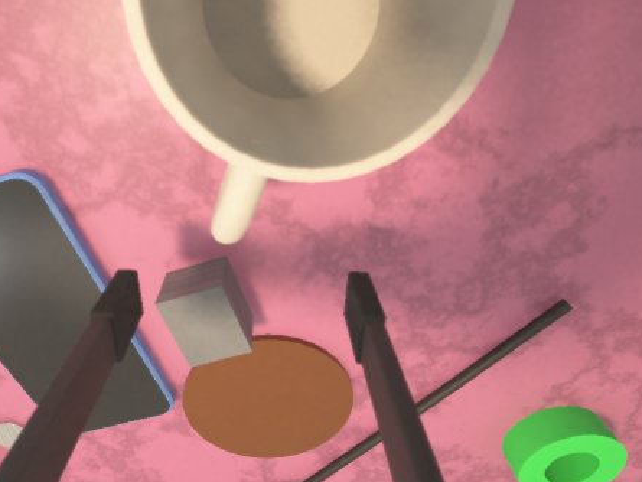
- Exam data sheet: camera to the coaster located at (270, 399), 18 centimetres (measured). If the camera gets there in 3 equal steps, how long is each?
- 6 centimetres
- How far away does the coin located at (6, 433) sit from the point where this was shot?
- around 17.5 centimetres
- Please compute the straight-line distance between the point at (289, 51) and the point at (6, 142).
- around 9.4 centimetres
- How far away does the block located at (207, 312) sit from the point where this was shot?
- around 13.3 centimetres
